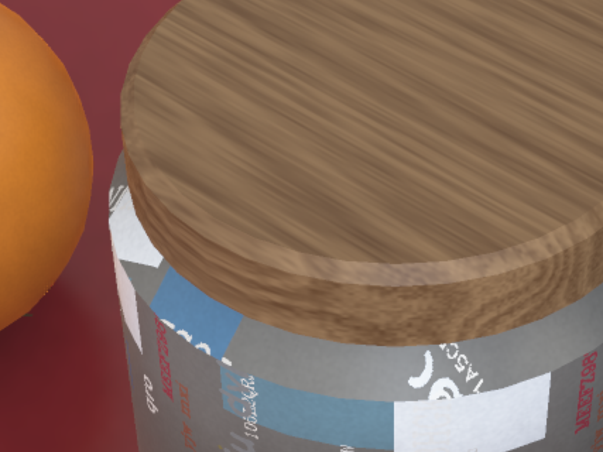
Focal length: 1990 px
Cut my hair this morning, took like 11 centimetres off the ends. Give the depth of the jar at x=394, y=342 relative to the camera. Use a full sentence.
The camera depth at the jar at x=394, y=342 is 25.7 centimetres.
